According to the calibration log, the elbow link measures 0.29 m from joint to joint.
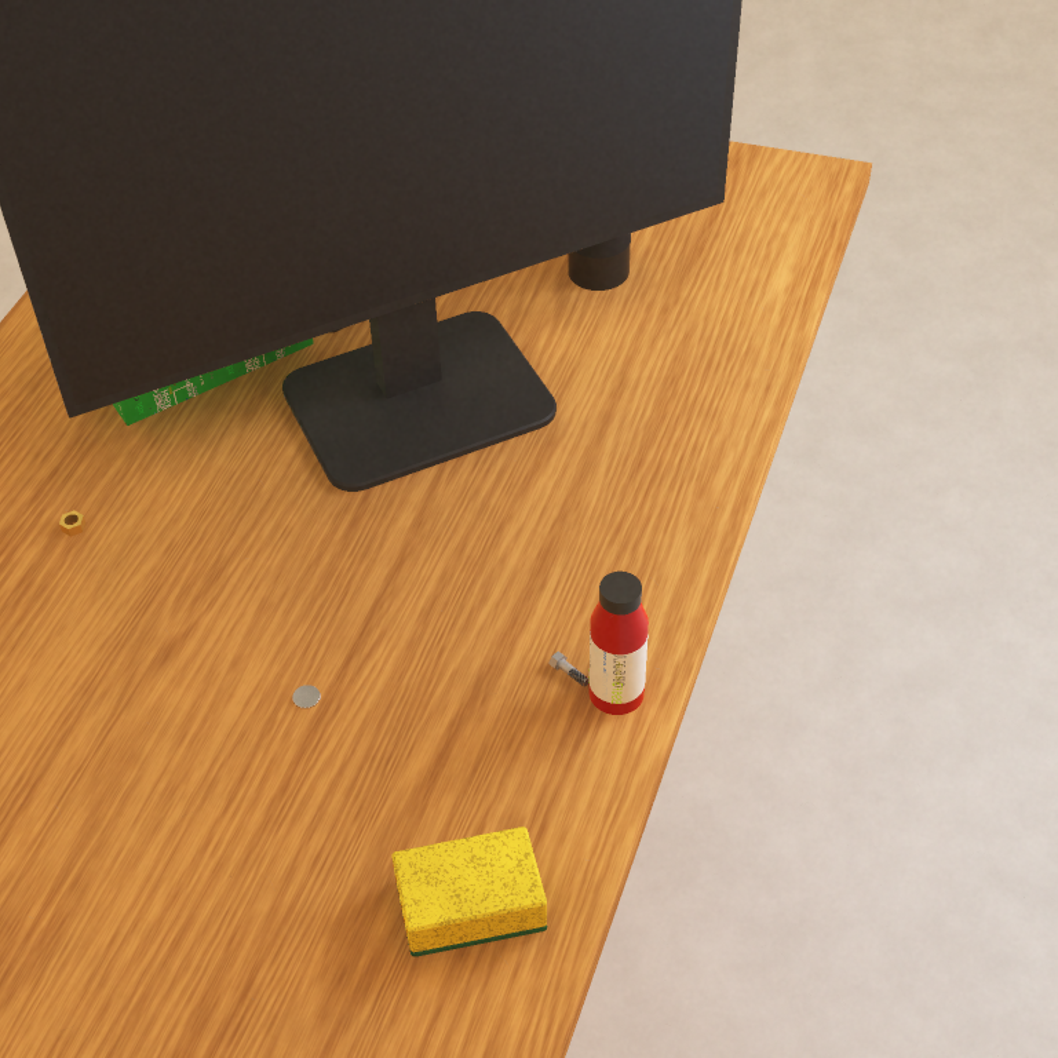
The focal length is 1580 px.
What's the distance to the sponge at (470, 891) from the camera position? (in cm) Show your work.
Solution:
Actual size ≈ 9.6 cm
Edges: (400, 905), (538, 877)
Apparent size = √((538 − 400)² + (905 − 877)²) = 141 px
Distance from the camera = focal length × actual size ÷ apparent size = 1580 × 9.6 ÷ 141 = 107.6 cm
